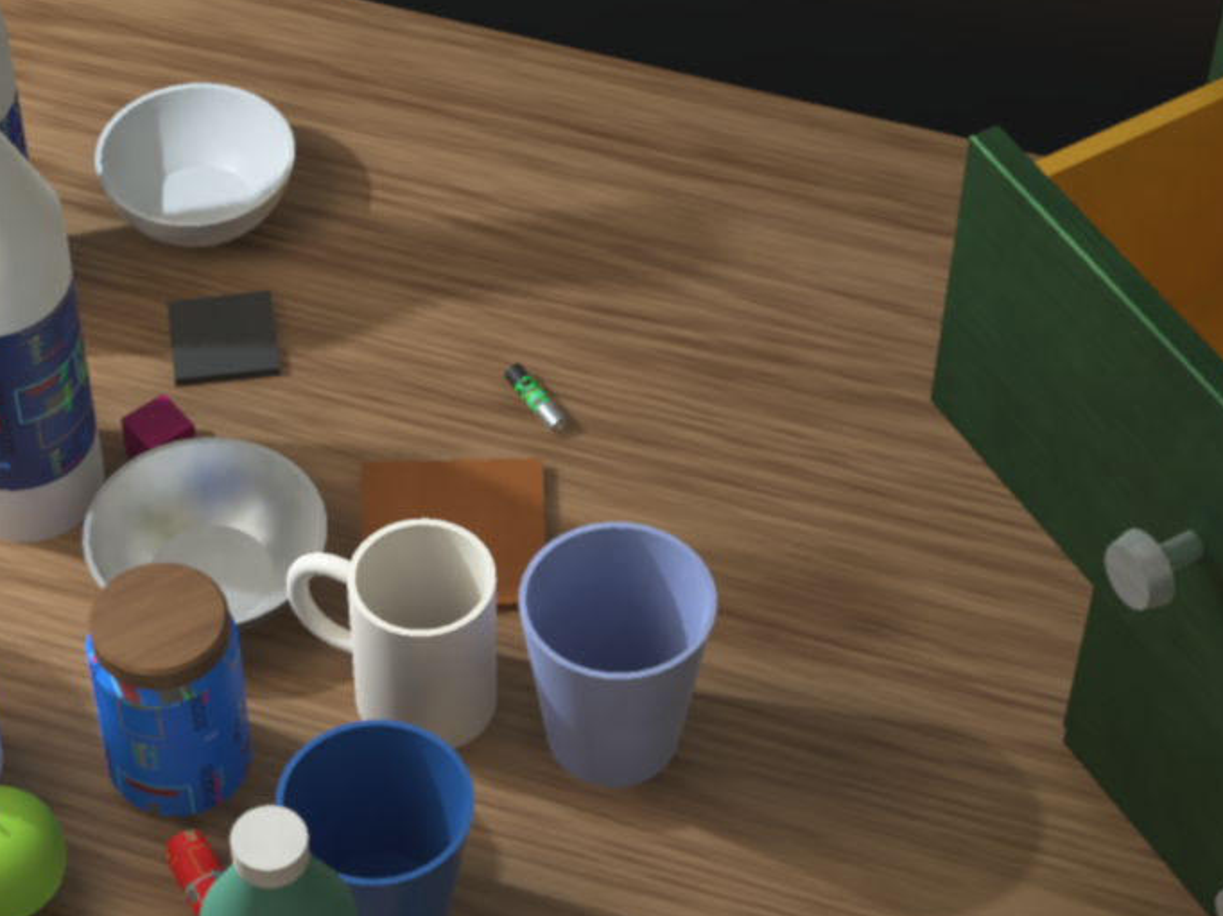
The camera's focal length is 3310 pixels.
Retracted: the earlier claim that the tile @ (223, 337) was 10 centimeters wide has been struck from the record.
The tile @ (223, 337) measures 5 centimeters across.
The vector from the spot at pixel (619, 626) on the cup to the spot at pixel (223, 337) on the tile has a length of 29 centimeters.
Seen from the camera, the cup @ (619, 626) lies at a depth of 154 centimeters.
